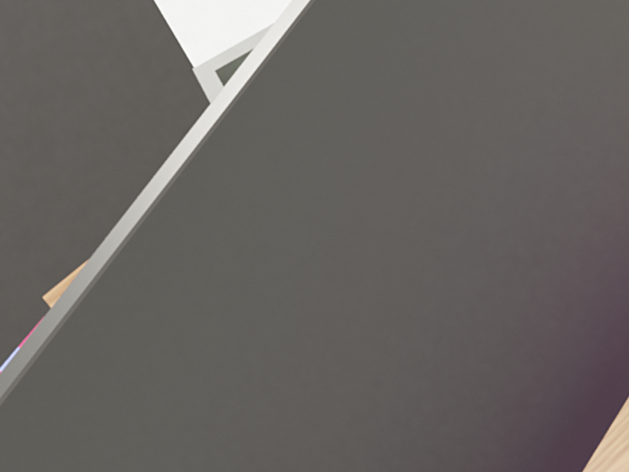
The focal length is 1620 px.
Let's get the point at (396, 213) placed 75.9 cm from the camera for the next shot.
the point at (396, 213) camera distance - 60.1 cm
